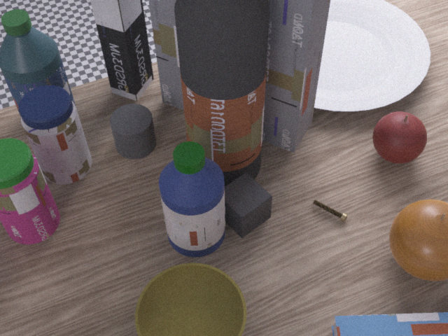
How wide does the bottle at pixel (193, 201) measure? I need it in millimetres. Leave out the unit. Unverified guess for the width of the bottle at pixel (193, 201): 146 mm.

62

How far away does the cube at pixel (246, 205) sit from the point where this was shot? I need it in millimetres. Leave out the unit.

638

